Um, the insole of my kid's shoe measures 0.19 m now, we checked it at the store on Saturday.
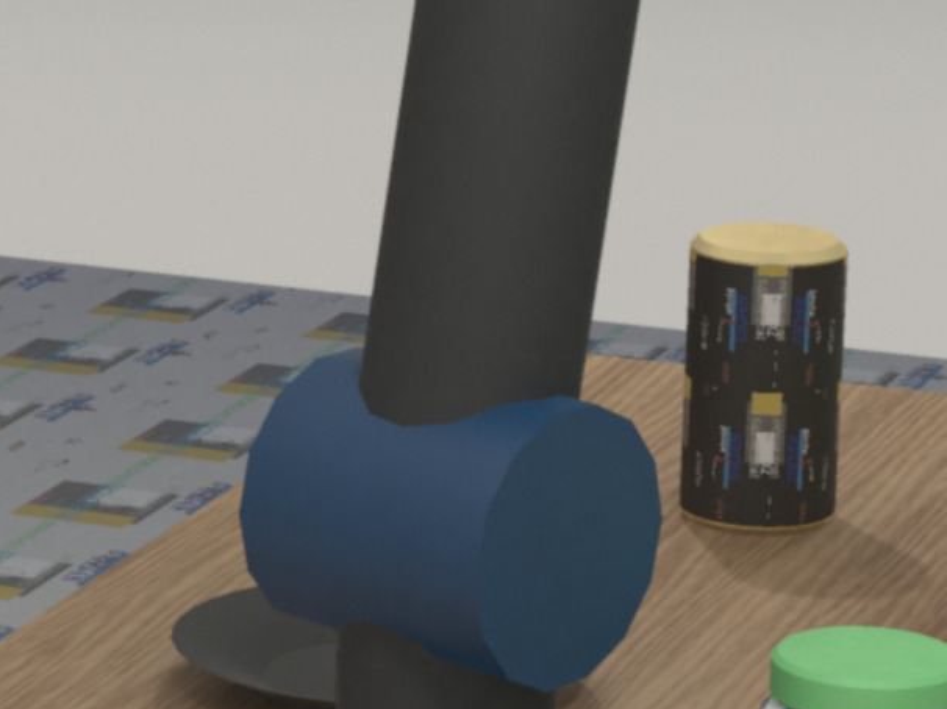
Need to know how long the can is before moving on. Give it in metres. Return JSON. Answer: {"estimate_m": 0.13}
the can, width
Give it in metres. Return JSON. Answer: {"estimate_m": 0.07}
